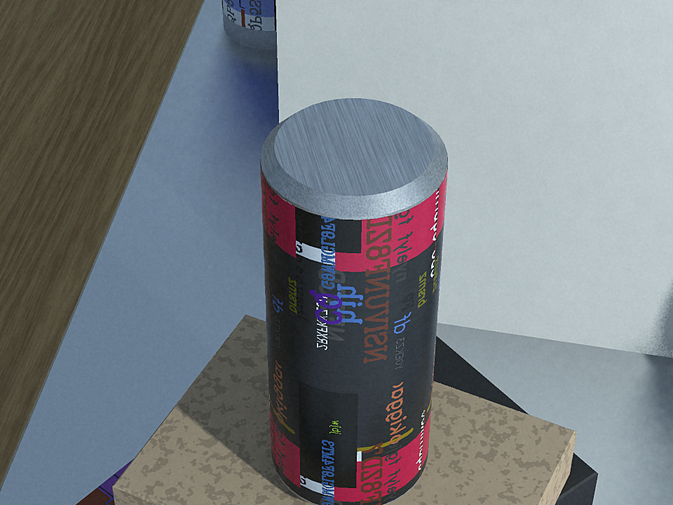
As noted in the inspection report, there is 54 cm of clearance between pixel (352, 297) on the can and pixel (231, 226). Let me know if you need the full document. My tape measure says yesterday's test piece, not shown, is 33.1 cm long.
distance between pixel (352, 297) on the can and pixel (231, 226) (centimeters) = 54
